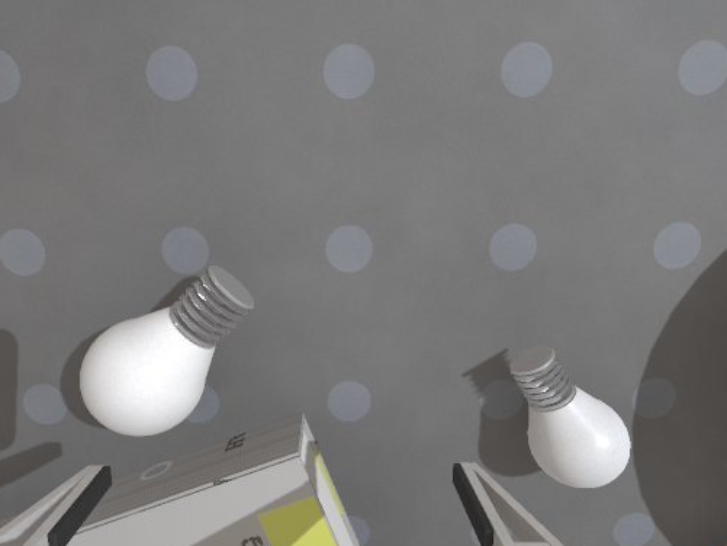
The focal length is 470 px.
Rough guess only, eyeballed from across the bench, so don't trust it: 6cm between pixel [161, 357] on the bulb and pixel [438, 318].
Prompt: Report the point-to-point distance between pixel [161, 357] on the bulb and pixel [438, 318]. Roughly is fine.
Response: About 8cm.

